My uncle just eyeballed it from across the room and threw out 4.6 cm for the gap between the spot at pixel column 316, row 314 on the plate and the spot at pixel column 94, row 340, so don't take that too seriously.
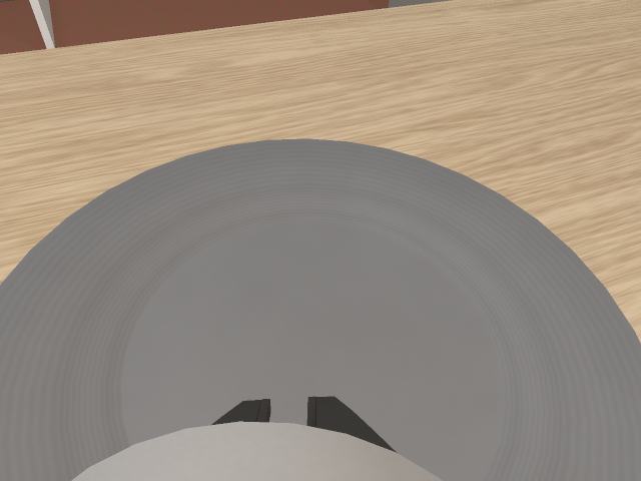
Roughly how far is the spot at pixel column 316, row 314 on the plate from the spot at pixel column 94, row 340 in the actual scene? 8.9 cm
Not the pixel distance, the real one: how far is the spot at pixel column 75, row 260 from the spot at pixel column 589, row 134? 31.8 cm
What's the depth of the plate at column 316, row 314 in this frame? 21.1 cm
